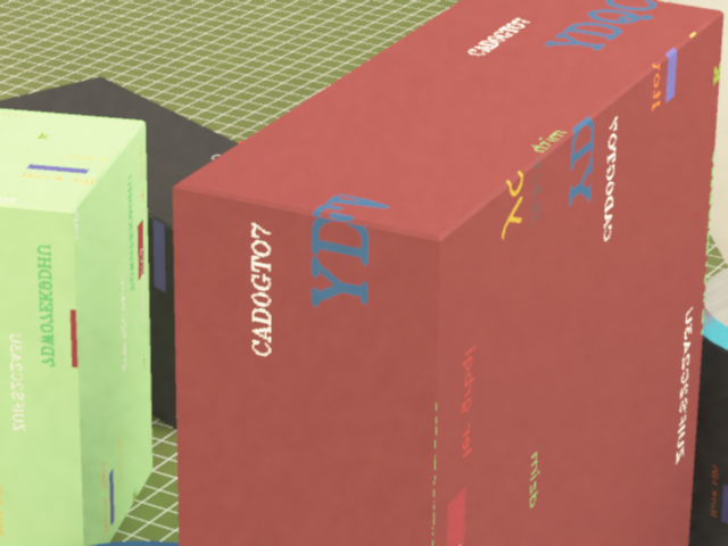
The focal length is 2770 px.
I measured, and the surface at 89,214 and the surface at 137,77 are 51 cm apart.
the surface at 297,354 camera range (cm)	61.4
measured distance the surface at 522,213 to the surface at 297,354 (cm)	6.1
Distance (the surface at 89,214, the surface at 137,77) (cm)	51
